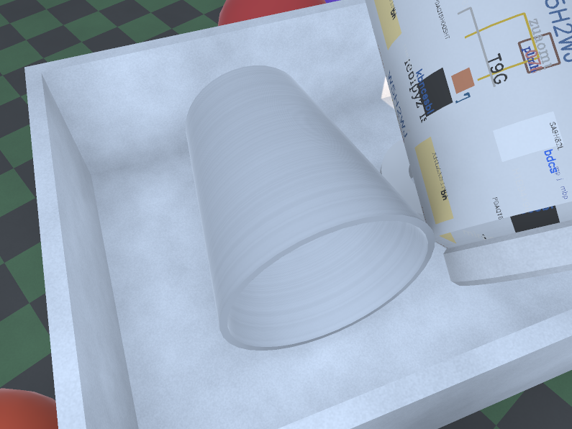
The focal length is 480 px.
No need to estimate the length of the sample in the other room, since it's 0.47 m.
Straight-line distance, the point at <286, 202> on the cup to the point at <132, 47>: 0.13 m.
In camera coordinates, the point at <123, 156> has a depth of 0.28 m.
